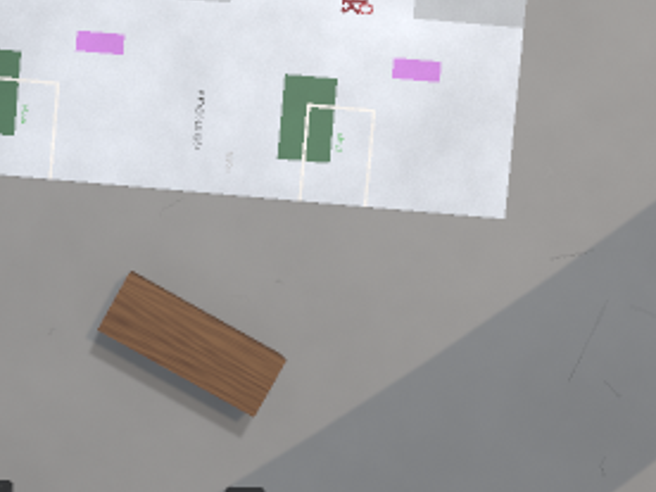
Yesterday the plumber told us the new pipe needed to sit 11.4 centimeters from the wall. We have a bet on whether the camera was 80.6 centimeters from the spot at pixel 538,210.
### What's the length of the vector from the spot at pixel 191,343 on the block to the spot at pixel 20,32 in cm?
14.6 centimeters

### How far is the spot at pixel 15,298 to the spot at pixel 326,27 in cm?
17.1 centimeters

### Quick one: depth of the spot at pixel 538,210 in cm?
33 centimeters

